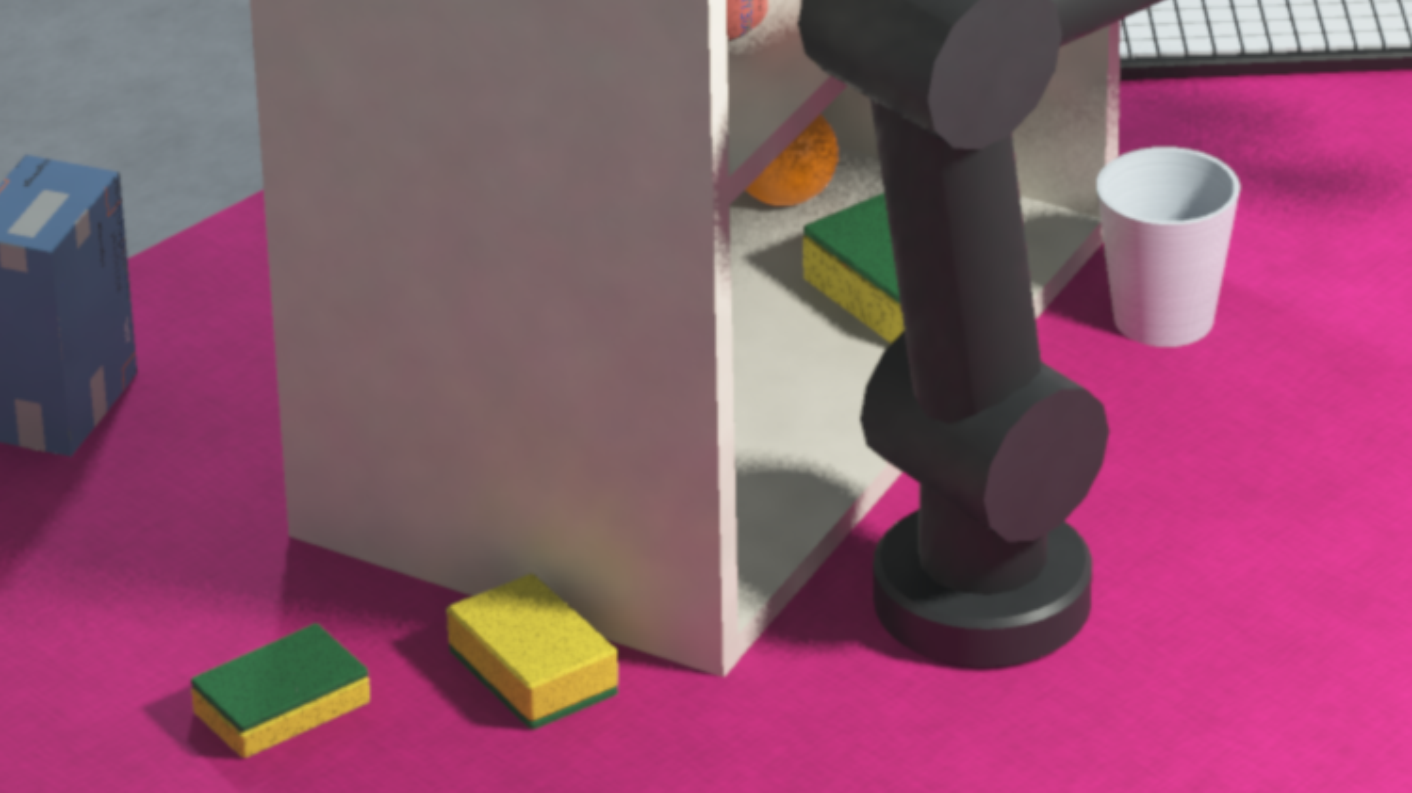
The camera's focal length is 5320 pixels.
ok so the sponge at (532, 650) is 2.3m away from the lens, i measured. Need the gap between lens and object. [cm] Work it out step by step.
Depth ~ 230.0 cm (from the question)
So the depth is 230.0 cm.
